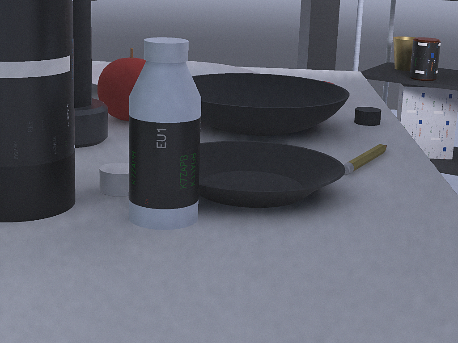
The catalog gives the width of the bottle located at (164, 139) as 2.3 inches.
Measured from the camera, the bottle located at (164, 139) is 27.5 inches away.
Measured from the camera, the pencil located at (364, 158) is 36.6 inches away.
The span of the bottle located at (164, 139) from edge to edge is 2.3 inches.
